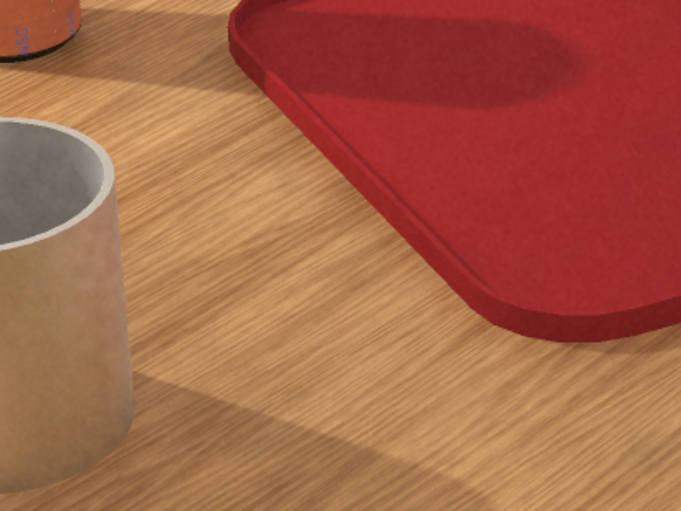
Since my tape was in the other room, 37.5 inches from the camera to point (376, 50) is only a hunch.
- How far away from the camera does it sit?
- 43.3 inches
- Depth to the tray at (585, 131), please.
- 41 inches
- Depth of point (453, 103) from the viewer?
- 41.8 inches
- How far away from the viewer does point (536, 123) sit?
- 41.2 inches
